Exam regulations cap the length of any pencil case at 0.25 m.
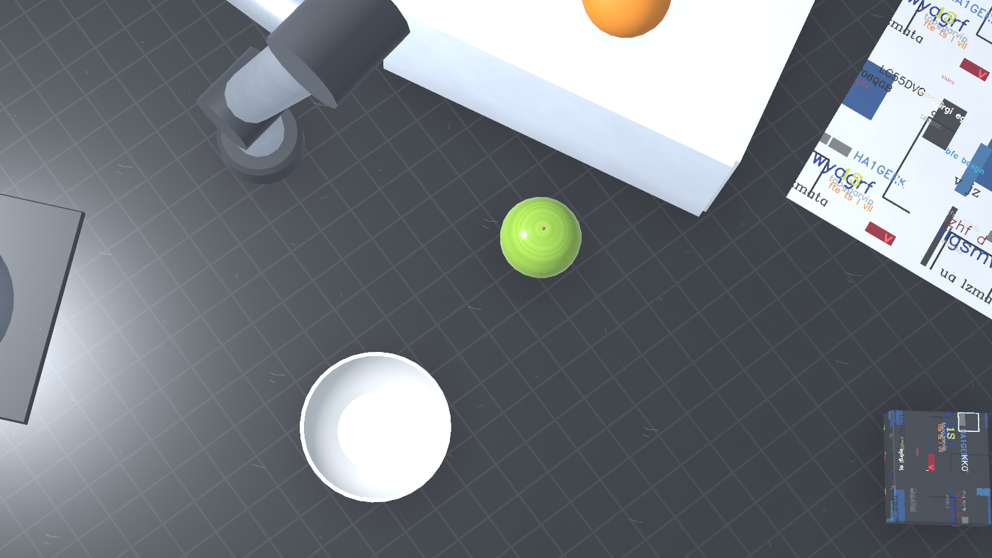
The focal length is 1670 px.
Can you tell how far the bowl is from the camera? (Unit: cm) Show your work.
Actual size ≈ 11.7 cm
Endpoints: (322, 480), (428, 374)
Apparent size = √((428 - 322)² + (480 - 374)²) = 150 px
Depth = focal length · actual size / apparent size = 1670 · 11.7 / 150 = 130.3 cm
